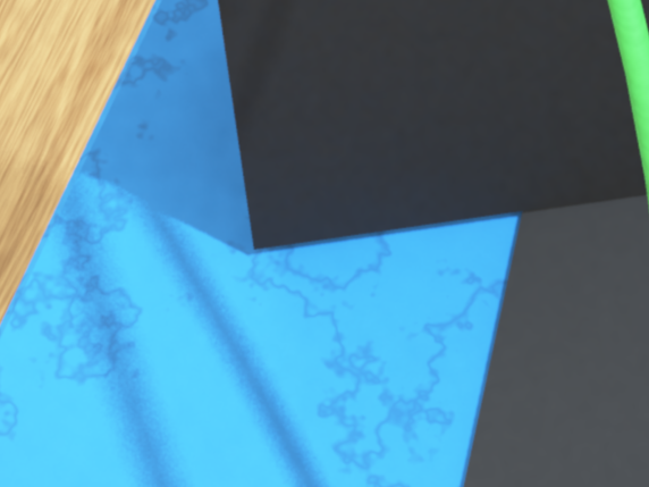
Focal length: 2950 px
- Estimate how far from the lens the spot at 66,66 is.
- 157.8 cm
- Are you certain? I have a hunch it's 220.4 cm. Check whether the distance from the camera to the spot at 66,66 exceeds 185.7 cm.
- No
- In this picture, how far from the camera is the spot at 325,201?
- 62.4 cm
